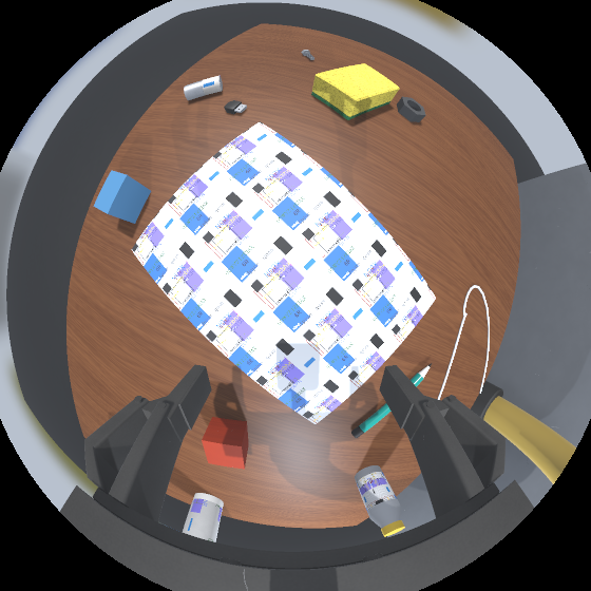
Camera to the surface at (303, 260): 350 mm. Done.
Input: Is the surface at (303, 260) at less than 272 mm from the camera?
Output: no
